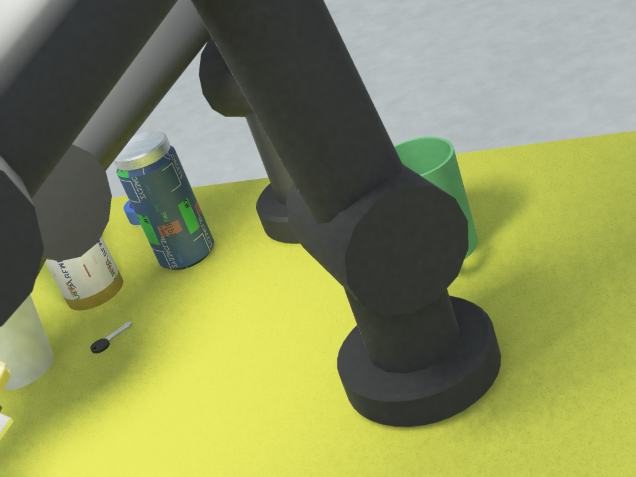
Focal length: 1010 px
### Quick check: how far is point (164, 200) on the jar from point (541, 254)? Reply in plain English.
roughly 397 millimeters

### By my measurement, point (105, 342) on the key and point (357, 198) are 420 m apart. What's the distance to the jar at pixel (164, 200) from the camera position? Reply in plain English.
That's 1064 millimeters.

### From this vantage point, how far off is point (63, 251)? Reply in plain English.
Estimated at 795 millimeters.

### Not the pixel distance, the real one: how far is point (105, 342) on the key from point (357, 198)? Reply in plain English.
About 425 millimeters, going by the photo. Is 420 m a typo?

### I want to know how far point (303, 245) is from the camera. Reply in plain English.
Its depth is about 799 millimeters.

